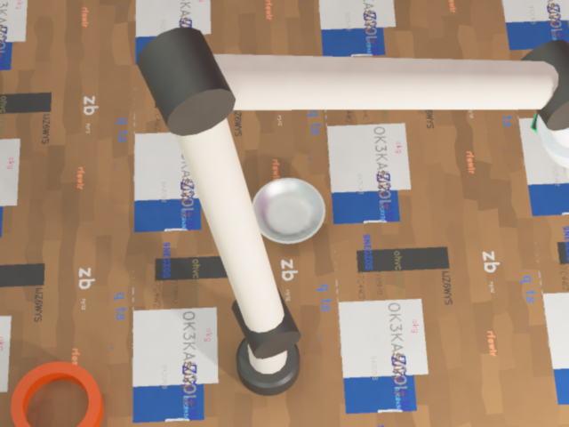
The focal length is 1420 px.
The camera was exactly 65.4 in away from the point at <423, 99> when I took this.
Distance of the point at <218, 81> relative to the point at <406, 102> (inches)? ~10.7 in
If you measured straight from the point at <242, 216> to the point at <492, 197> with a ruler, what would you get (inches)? ~32.4 in
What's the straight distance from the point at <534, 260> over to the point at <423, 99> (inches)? ~33.1 in
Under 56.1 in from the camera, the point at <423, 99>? no
